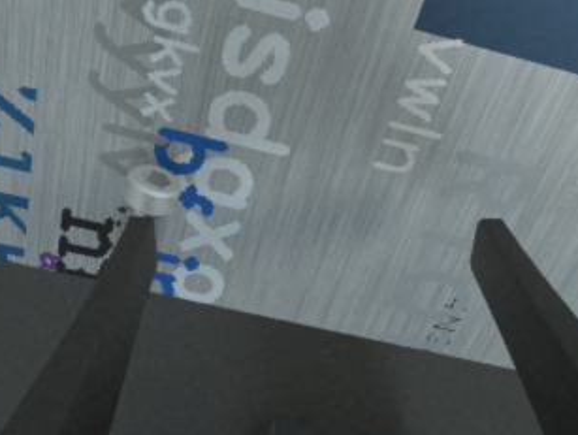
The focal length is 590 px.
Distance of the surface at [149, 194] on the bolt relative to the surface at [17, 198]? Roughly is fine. Around 5 cm, point to point.
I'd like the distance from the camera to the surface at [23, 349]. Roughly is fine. About 133 cm from the camera.
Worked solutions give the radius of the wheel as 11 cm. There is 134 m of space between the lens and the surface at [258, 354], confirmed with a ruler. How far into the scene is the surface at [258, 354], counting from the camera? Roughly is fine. 134 m can't be right. It looks like about 134 cm.
